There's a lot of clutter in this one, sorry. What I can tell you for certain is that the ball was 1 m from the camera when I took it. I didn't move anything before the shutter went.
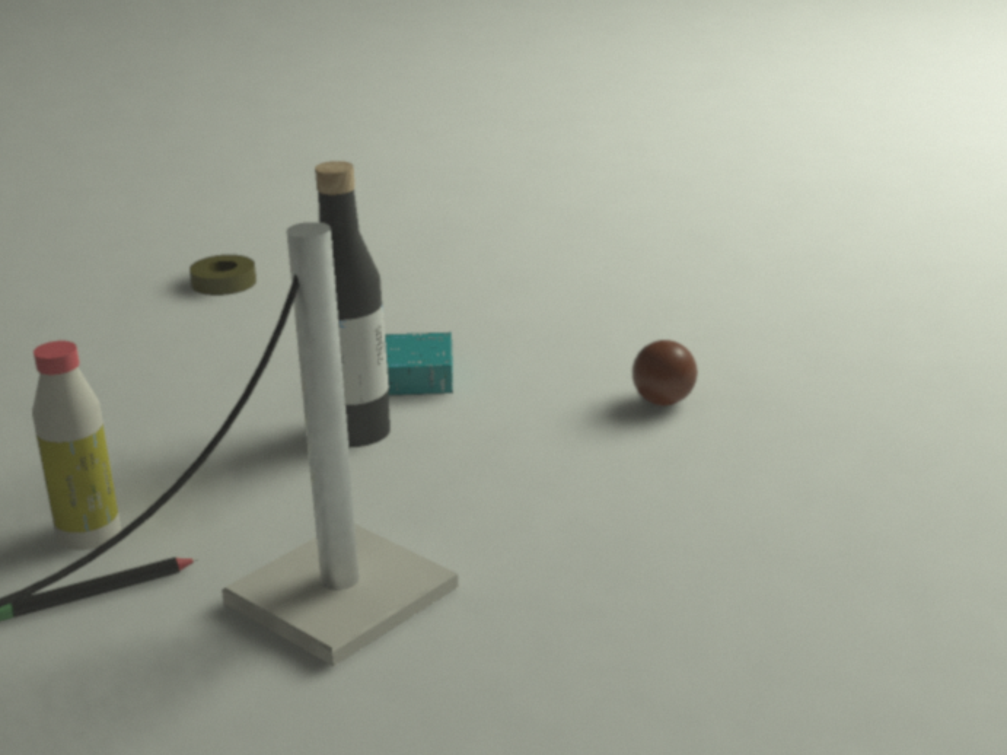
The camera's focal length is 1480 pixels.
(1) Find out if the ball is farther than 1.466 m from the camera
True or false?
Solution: False.
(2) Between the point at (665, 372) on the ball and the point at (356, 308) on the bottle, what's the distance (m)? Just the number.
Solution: 0.215
